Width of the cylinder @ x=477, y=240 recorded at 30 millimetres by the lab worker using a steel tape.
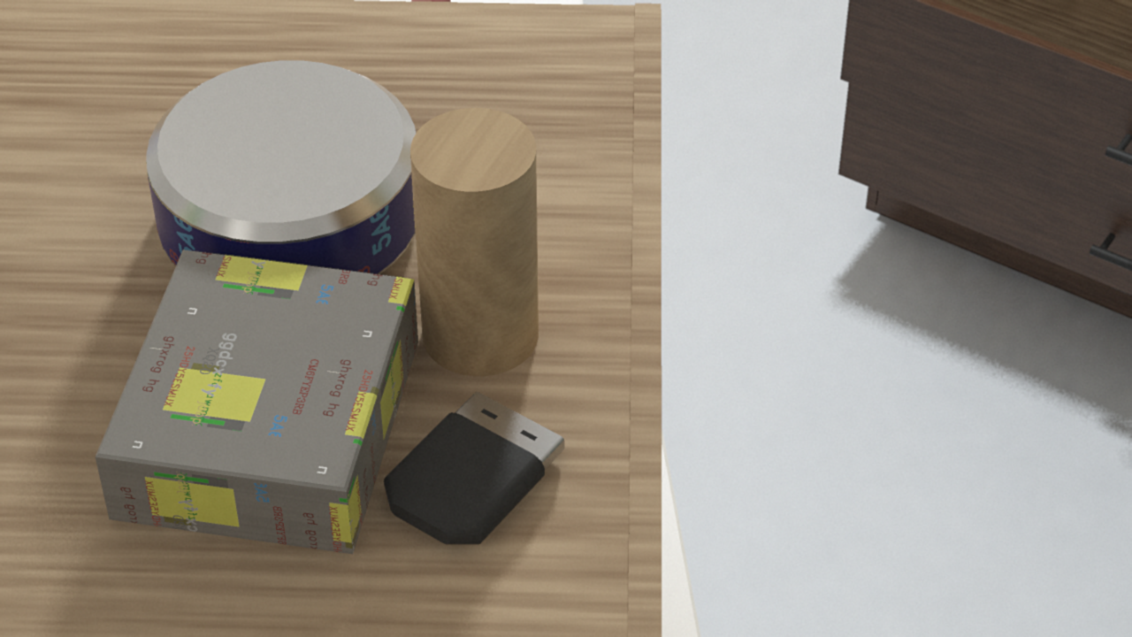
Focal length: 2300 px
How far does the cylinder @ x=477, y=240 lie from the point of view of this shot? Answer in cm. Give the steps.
Physical size = 3.0 cm (your figure)
Edge pixels: (416, 242), (537, 241)
Size in the image = √((537 - 416)² + (242 - 241)²) = 121 px
Depth = focal length × physical size / size in the image = 2300 × 3.0 / 121 = 57.0 cm
